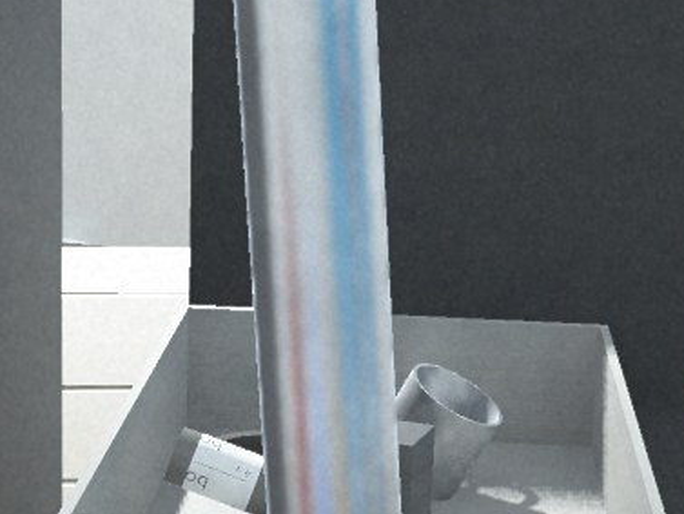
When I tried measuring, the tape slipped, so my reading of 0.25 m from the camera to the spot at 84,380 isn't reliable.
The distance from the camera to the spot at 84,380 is 2.7 m.
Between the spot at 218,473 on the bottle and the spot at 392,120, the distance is 0.63 m.
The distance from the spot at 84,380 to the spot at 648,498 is 1.46 m.
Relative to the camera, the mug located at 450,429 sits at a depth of 1.65 m.
